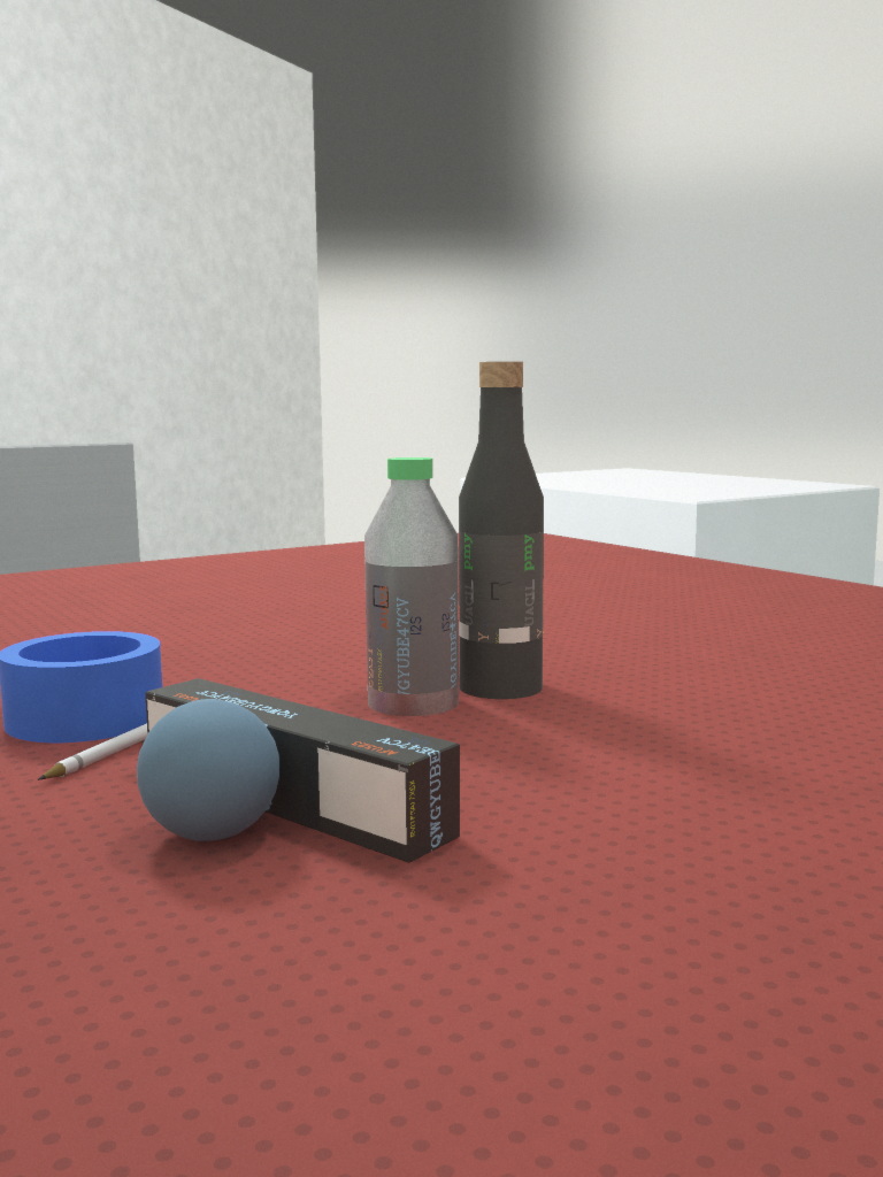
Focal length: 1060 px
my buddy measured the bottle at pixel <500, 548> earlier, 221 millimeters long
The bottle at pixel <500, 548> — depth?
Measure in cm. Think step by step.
True span = 22.1 cm (your figure)
Opposite edges: (501, 361), (501, 698)
Apparent span = 698 - 361 = 337 px
Distance from the camera = focal length * true span / apparent span = 1060 * 22.1 / 337 = 69.5 cm
